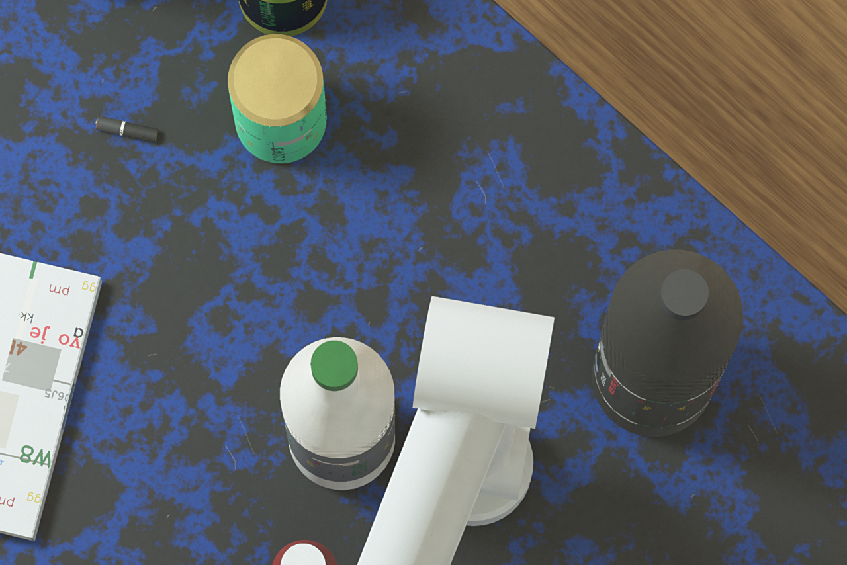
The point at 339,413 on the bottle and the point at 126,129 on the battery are 0.36 m apart.
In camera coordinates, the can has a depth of 2.59 m.
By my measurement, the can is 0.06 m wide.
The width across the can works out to 0.06 m.
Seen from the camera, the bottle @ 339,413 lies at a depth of 2.27 m.
